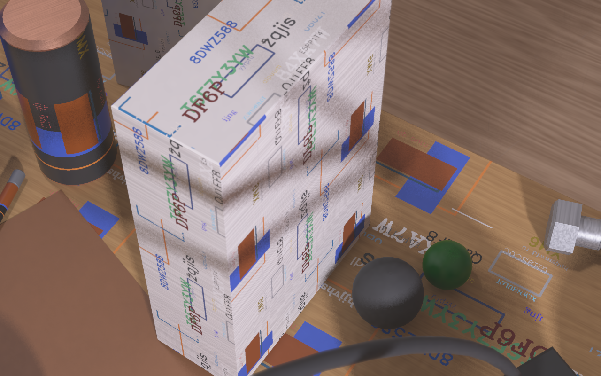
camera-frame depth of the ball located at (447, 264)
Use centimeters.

I'd say 64.6 cm.

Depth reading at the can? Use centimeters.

The can sits about 63.7 cm away.

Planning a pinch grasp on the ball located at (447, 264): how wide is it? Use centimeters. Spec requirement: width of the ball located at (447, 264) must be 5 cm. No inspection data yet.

Something like 3 cm.

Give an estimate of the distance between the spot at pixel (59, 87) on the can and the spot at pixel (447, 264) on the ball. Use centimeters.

Close to 25.3 cm.

